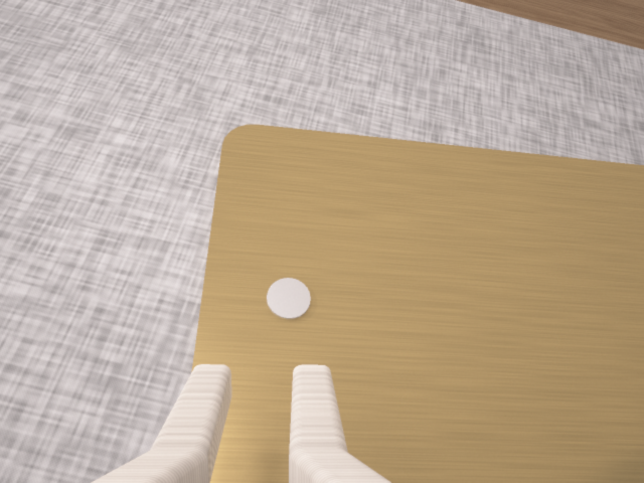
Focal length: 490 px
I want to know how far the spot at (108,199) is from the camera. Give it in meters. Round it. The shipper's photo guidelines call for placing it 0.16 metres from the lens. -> Looks like 0.22 metres.
